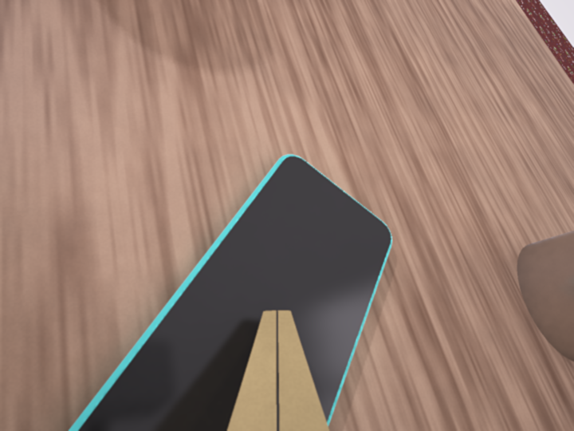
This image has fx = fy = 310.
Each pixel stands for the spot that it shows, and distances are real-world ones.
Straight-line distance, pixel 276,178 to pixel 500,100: 283 millimetres.
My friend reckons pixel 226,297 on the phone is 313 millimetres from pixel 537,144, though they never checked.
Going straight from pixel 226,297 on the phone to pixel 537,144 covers 338 millimetres.
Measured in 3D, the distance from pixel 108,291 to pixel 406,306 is 132 millimetres.
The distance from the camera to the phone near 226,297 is 114 millimetres.
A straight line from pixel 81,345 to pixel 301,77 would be 175 millimetres long.
